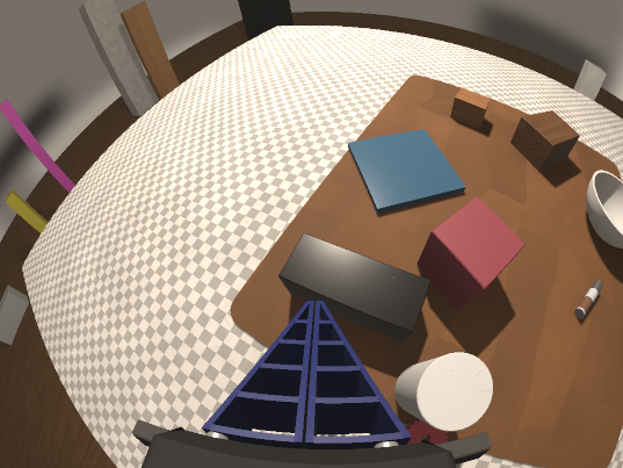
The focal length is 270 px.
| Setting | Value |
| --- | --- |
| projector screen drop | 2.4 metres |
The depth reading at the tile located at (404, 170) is 0.227 metres.
